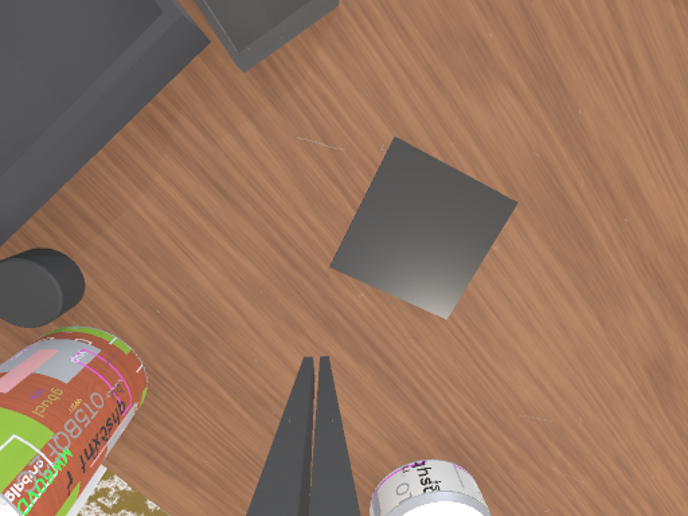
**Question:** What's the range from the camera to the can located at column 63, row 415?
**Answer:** Approx. 0.172 m.

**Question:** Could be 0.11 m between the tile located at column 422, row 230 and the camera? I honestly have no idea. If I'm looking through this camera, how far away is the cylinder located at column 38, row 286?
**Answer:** Approx. 0.198 m.

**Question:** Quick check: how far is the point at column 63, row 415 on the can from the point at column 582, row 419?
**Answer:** Approx. 0.329 m.

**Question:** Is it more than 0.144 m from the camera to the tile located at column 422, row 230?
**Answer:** Yes.

